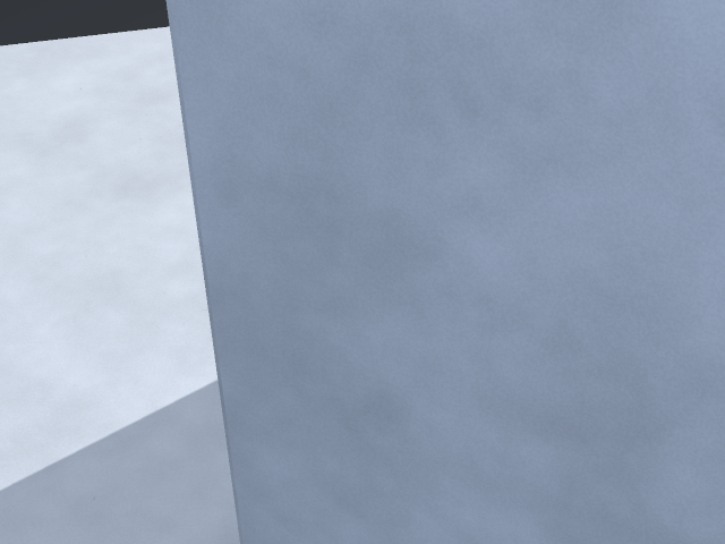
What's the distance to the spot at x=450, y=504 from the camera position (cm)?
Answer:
Roughly 41.9 centimeters.
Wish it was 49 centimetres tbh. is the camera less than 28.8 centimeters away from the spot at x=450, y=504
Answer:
No.
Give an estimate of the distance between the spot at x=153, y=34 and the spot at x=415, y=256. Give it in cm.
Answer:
Roughly 53.5 centimeters.
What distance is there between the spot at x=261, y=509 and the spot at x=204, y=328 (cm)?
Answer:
Roughly 18.5 centimeters.
